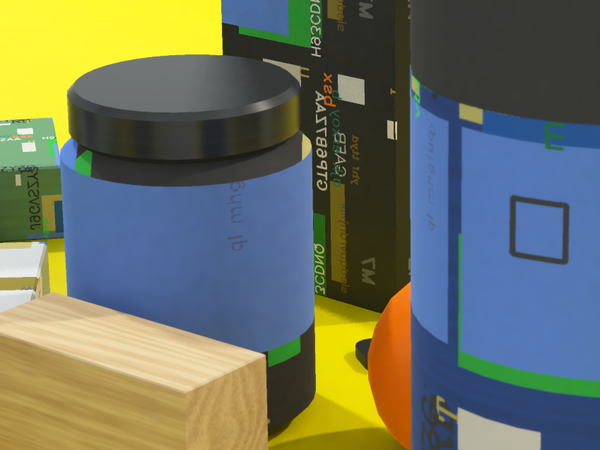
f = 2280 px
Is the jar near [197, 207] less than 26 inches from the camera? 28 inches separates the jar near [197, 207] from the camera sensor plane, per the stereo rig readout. no
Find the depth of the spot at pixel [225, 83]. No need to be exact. The depth is 29 inches.
